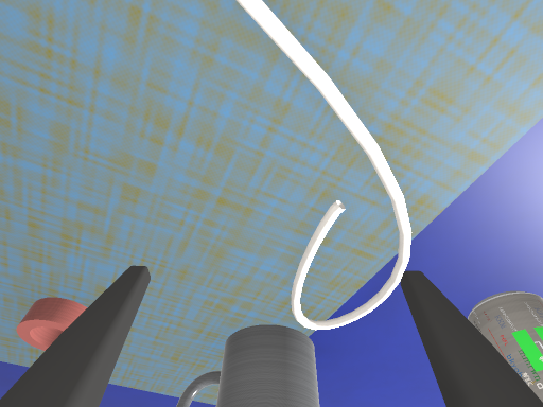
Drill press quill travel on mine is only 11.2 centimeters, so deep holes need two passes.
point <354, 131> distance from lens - 14.6 centimeters
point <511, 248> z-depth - 20.1 centimeters
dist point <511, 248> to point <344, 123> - 14.8 centimeters
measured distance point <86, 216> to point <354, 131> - 16.2 centimeters
